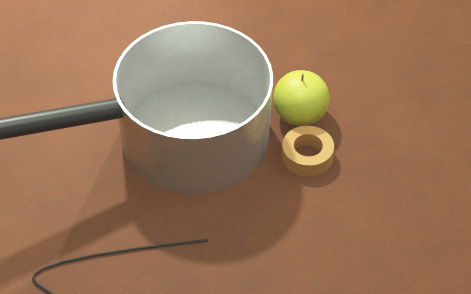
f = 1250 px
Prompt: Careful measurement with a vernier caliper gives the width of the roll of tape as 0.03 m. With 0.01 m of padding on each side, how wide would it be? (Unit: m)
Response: That comes to 0.05 m.

